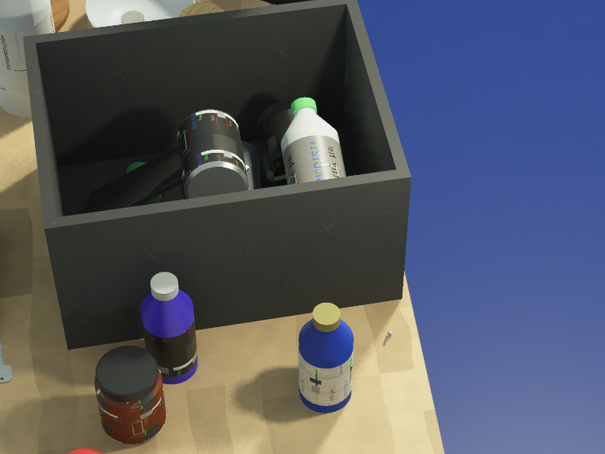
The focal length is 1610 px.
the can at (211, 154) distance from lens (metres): 1.83
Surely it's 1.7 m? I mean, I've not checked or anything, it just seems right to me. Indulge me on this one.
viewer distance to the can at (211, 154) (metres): 1.83
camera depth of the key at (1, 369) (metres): 1.86
